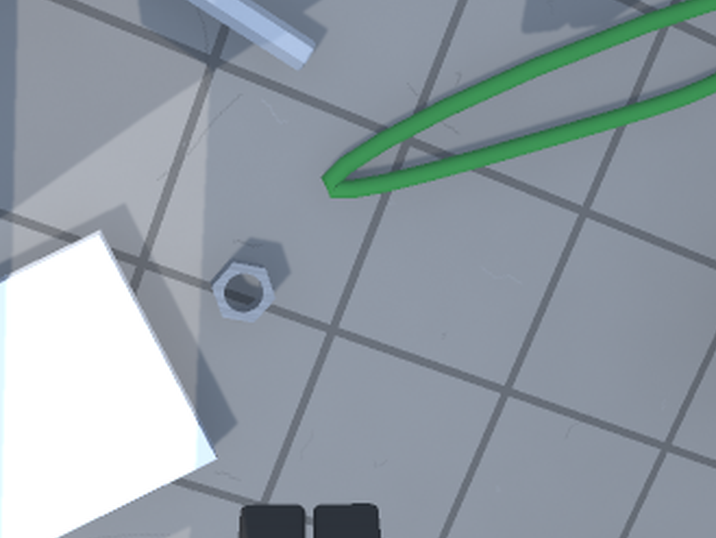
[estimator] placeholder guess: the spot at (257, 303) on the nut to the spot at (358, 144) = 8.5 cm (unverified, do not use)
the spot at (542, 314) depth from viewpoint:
25.2 cm
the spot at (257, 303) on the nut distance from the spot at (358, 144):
4.3 cm
